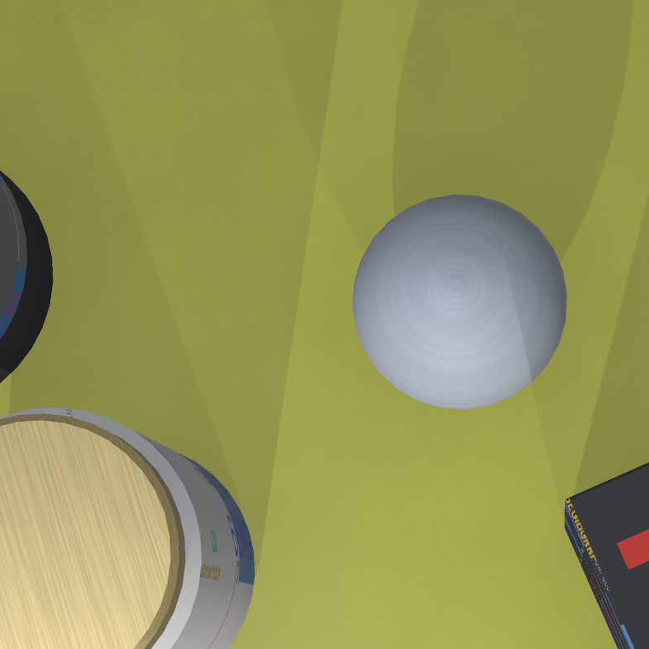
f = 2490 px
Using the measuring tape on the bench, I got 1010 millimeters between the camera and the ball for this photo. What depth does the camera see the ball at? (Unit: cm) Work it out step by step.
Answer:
Distance ~ 101.0 cm (from the question)
So the depth is 101.0 cm.
